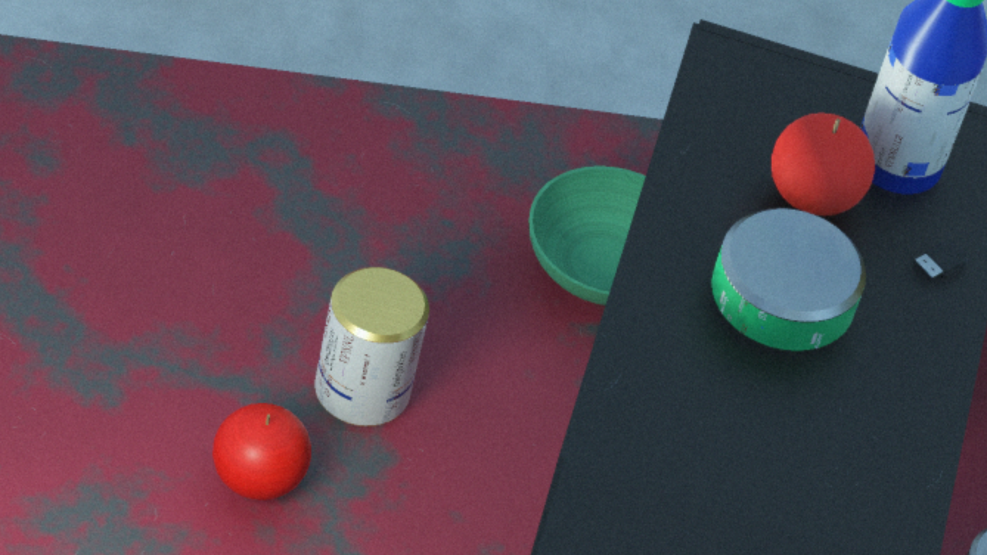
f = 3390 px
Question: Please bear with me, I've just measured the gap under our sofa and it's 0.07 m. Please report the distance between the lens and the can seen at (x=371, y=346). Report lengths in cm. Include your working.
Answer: Real span ≈ 12.6 cm
Edge pixels: (353, 424), (388, 268)
Span in pixels = sqrt((388 - 353)^2 + (424 - 268)^2) = 160 px
Depth = focal length * real span / span in pixels = 3390 * 12.6 / 160 = 267.0 cm
